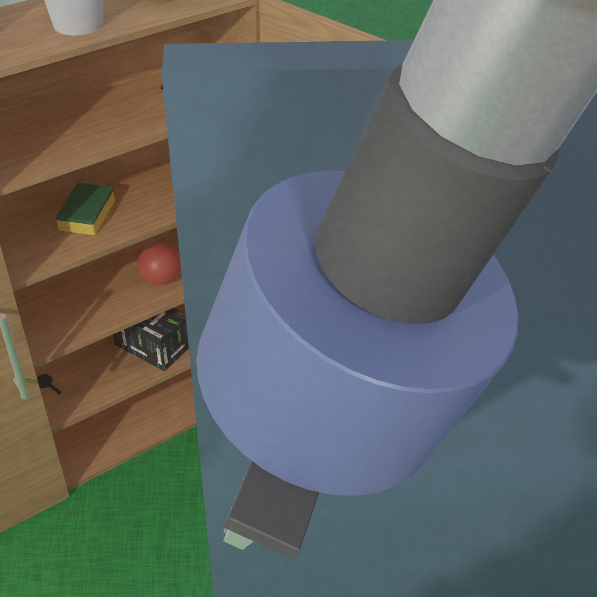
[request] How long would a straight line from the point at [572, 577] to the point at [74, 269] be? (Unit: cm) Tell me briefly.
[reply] Just about 108.3 cm.
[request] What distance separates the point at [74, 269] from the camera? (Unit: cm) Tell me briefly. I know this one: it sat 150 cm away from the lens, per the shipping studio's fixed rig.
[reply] 150 cm from the camera.
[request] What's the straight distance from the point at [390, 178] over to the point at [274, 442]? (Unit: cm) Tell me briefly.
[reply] Straight line: 8.5 cm.
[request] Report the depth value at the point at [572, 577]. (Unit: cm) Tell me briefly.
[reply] 55.5 cm.
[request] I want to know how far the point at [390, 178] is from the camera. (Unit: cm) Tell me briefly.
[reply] Depth: 21.2 cm.
